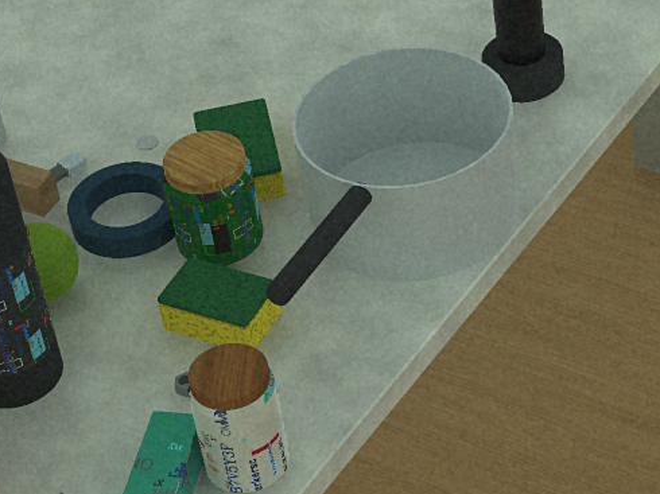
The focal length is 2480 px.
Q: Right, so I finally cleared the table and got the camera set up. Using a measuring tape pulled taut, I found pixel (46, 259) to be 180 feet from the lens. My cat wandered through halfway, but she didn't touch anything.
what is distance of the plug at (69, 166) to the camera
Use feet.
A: 7.9 feet
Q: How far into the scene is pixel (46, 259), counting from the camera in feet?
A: That 180 feet doesn't fit this picture. I'd estimate 7.3 feet.
